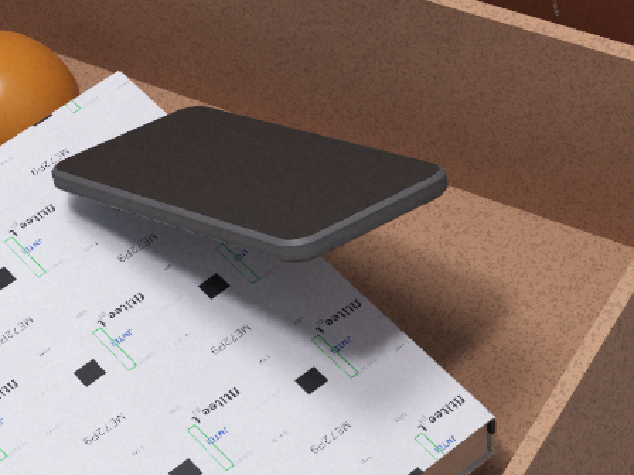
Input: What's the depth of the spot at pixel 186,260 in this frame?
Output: 82.1 centimetres
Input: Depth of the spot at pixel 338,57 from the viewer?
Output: 85.7 centimetres
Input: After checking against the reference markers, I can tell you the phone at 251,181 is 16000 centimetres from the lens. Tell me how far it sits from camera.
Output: 16000 centimetres can't be right. It looks like about 77.2 centimetres.
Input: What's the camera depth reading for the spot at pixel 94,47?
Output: 96.6 centimetres
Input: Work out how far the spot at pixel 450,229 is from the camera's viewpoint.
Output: 87.7 centimetres
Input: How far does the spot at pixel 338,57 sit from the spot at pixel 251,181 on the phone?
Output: 10.3 centimetres
